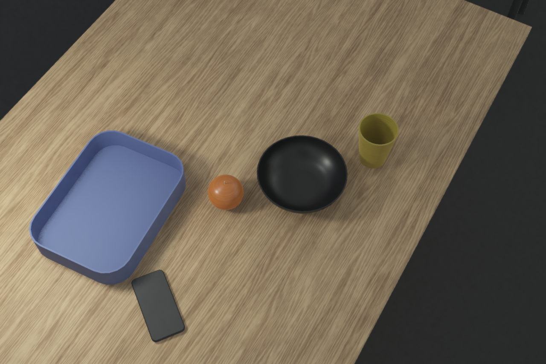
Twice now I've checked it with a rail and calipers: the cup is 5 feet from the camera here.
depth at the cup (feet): 5
